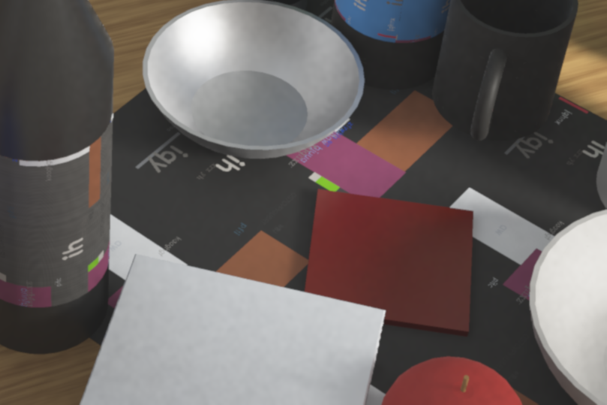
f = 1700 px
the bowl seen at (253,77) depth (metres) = 1.081
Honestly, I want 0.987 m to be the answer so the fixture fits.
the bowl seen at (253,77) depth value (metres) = 1.081
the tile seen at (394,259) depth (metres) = 0.975
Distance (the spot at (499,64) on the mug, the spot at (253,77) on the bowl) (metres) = 0.164
